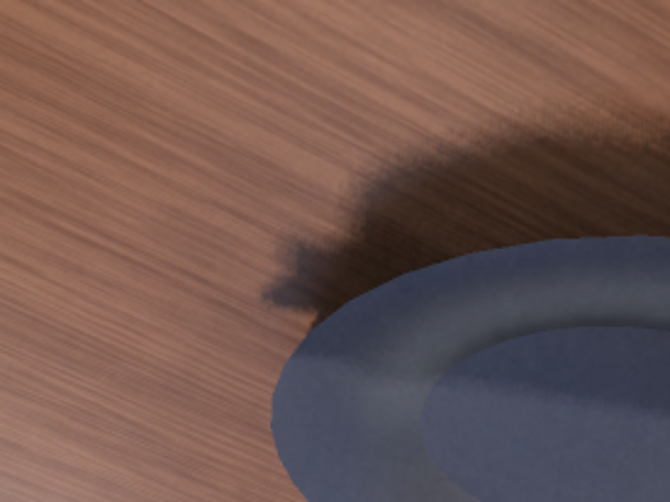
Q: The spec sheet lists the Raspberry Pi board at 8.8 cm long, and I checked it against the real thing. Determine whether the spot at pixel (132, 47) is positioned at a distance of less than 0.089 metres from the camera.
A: No.
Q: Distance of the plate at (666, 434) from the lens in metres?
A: Approximately 0.17 metres.
